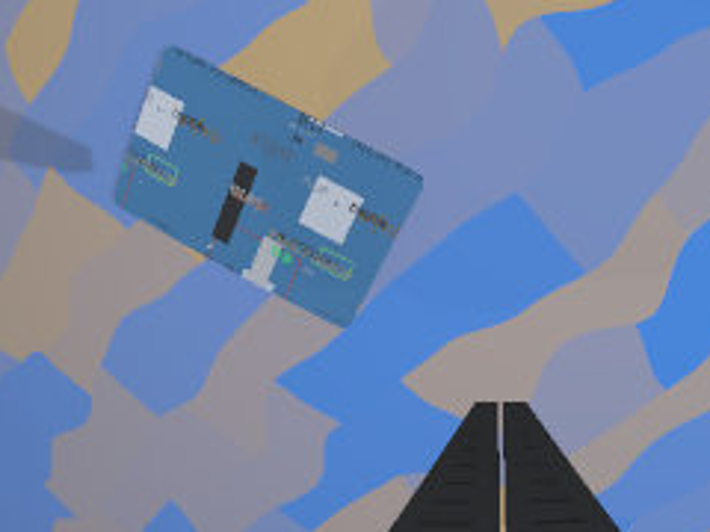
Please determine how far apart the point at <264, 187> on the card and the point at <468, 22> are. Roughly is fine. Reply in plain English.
7 cm or so.
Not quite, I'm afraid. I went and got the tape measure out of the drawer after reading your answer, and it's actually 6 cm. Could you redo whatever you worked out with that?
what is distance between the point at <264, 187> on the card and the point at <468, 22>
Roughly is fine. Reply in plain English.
The answer is 6 cm.
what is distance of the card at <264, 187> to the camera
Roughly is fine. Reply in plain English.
The camera is 14 cm from the card at <264, 187>.
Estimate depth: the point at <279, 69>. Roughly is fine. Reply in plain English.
Depth: 13 cm.
